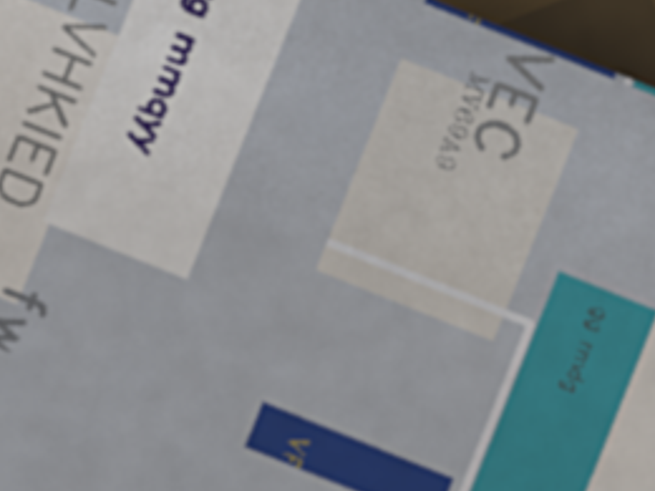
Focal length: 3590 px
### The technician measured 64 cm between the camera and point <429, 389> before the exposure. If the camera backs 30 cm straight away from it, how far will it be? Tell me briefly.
Going by the figure you gave, it's 94 cm.

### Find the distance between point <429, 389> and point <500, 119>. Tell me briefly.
I get 5 cm.

